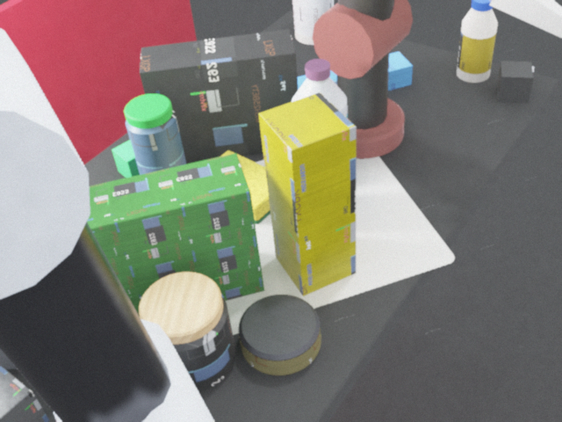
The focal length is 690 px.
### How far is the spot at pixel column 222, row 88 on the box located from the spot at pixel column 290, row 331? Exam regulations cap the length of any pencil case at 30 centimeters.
35.5 centimeters

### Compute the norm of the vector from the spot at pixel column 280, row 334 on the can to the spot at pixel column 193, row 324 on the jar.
10.2 centimeters

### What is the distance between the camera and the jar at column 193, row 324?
63.9 centimeters

